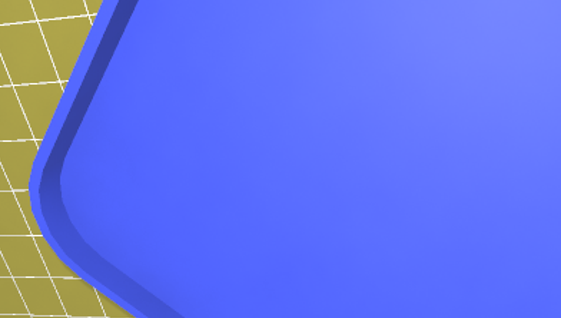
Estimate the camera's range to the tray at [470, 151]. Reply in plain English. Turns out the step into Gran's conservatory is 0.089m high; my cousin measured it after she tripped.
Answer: Looks like 0.208m.
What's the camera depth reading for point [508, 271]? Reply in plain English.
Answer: Somewhere near 0.218m.
